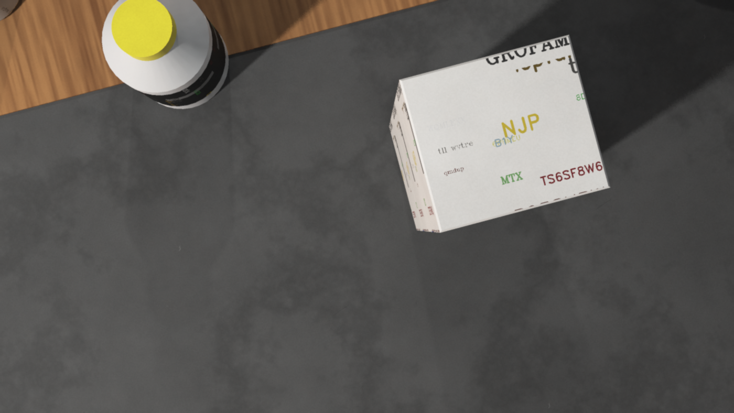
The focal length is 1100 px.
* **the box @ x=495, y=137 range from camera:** 447 mm.
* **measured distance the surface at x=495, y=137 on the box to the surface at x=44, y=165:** 325 mm.
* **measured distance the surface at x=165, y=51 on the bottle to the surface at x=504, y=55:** 188 mm.
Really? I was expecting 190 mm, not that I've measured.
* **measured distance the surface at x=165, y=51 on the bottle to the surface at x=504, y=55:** 188 mm.
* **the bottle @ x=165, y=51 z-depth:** 551 mm.
